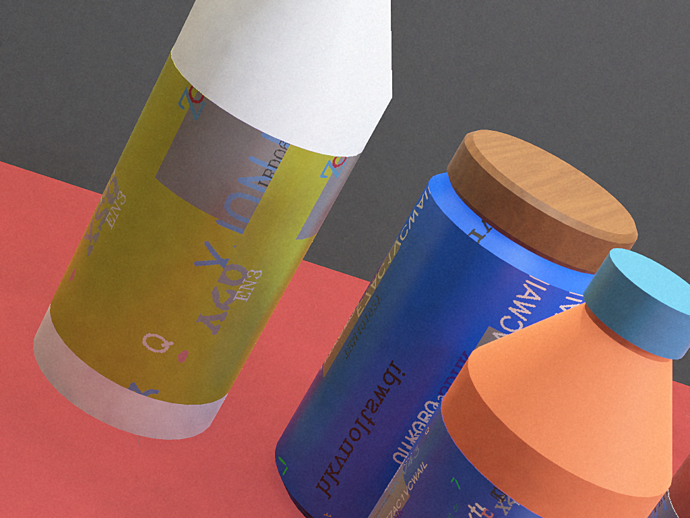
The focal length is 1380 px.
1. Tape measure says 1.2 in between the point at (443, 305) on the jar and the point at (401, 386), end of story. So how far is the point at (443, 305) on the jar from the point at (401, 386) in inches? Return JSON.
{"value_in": 1.2}
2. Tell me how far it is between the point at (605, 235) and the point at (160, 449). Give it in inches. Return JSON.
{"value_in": 6.3}
